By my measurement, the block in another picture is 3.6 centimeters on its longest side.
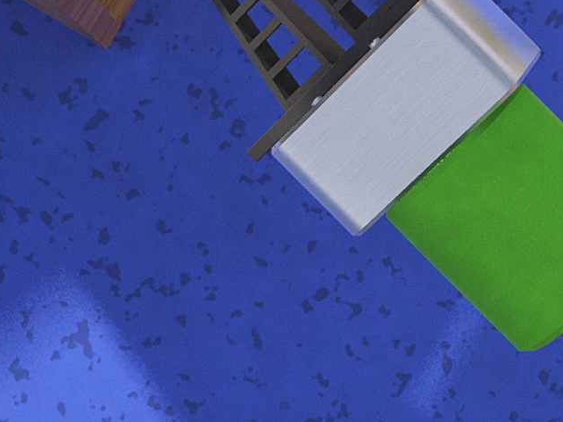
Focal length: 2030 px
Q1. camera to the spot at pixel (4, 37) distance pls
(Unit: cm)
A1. 115.4

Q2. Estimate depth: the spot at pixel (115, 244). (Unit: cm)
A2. 115

